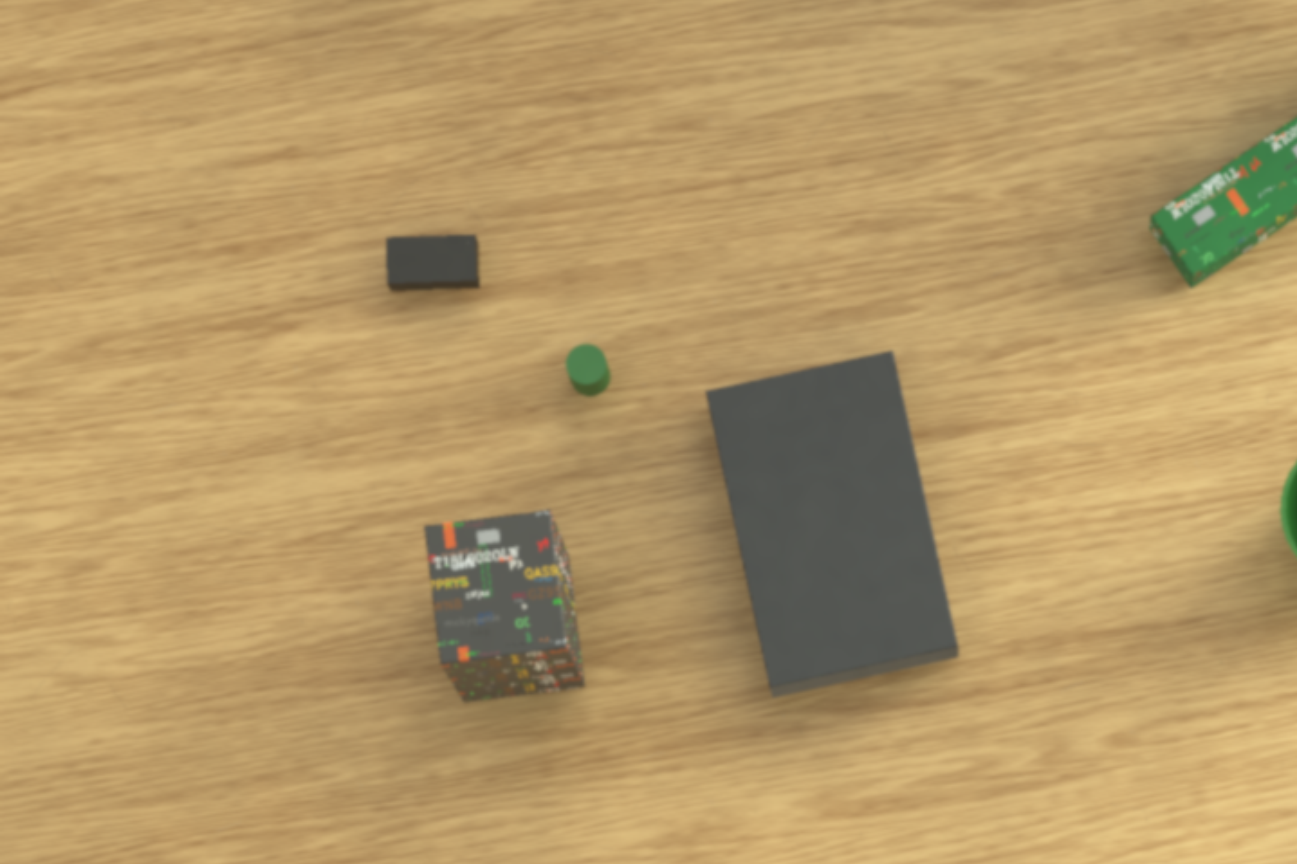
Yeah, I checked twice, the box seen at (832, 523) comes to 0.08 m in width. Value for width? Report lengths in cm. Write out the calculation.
Physical span = 8.0 cm (given)
No estimate is needed, so the answer is 8.0 cm.
